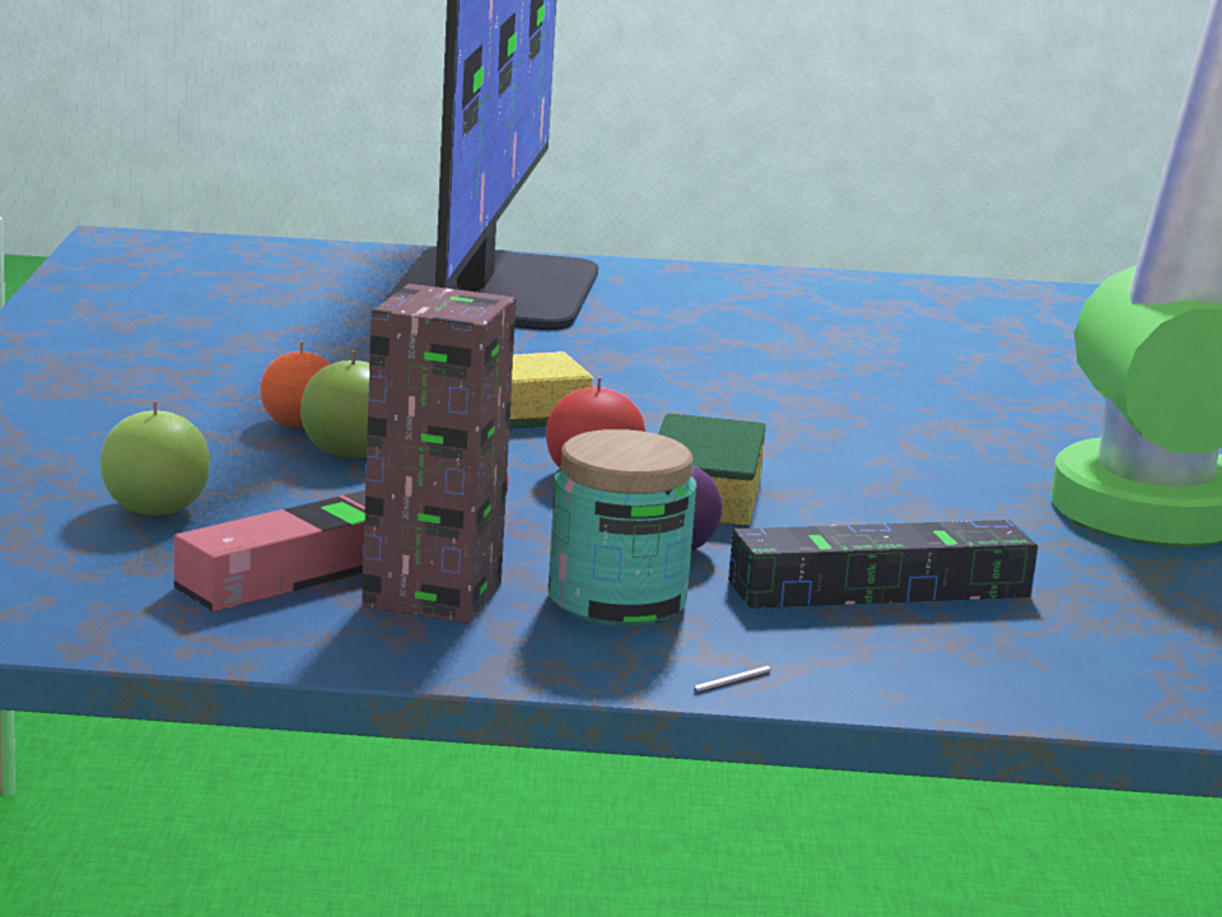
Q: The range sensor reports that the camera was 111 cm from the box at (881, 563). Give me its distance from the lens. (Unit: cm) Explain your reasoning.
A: Depth ≈ 111.0 cm (given)
There's nothing to calculate: the depth is 111.0 cm.
